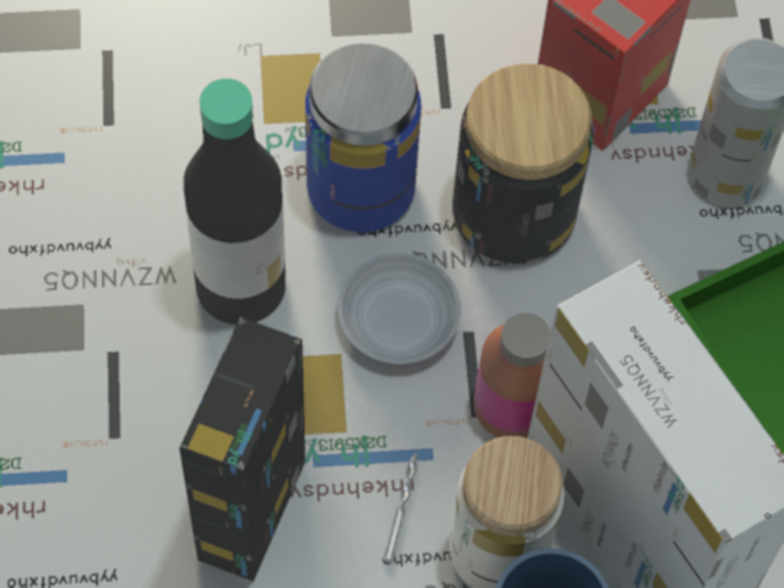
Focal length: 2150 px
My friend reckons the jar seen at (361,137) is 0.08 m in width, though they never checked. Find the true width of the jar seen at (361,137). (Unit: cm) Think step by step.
Distance ≈ 136.4 cm
Edge pixels: (305, 137), (419, 137)
Apparent size = 419 - 305 = 114 px
Physical size = distance * apparent size / focal length = 136.4 * 114 / 2150 = 7.2 cm
